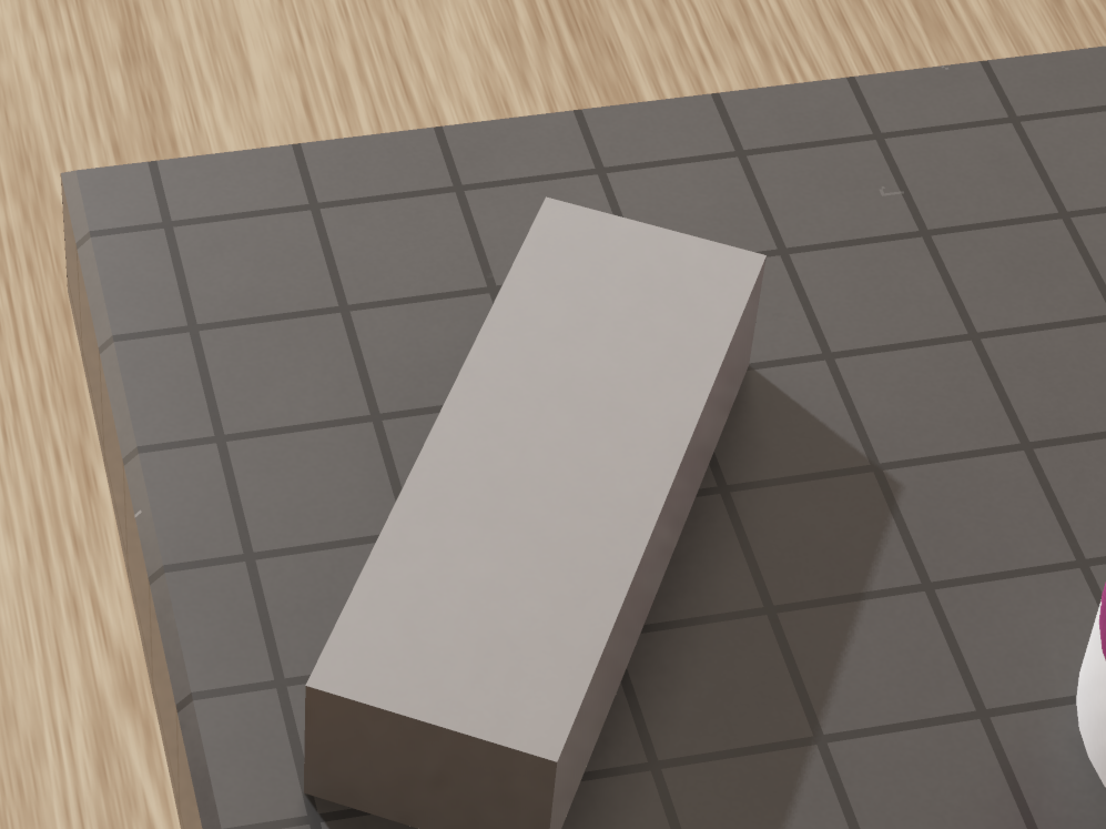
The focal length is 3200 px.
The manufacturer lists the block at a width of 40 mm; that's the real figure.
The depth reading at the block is 444 mm.
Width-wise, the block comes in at 40 mm.
